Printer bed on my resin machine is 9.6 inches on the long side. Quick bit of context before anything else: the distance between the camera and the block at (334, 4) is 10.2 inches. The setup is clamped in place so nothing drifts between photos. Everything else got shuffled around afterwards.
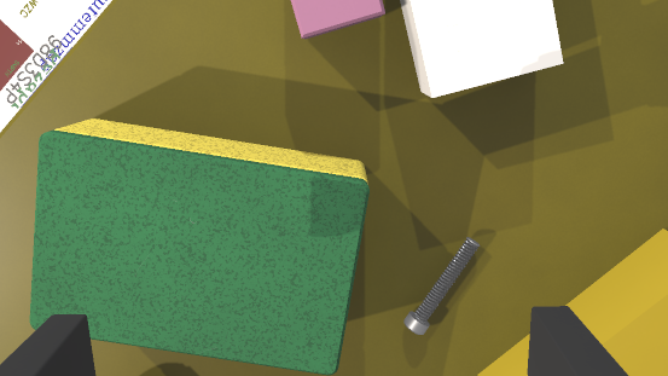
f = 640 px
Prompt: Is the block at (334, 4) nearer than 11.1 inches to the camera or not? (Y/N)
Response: Y.

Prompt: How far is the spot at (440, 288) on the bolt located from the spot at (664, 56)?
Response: Between the spot at (440, 288) on the bolt and the spot at (664, 56), the distance is 5.9 inches.

